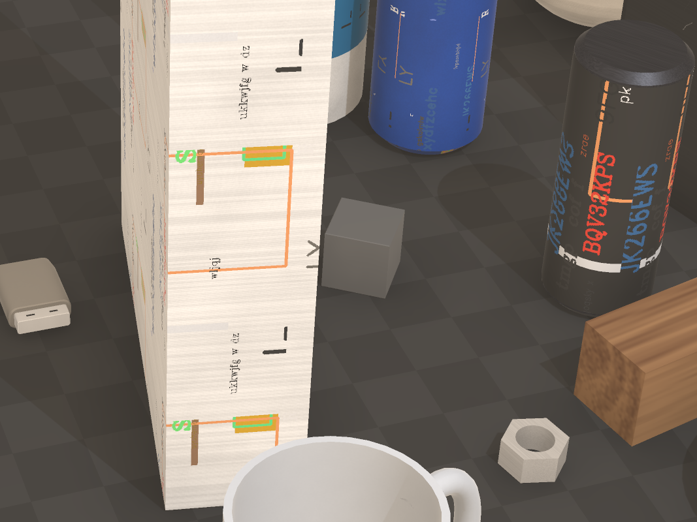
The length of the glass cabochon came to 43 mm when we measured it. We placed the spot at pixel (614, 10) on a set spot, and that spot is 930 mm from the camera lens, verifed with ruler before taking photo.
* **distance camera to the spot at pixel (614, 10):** 930 mm
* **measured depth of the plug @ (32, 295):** 762 mm
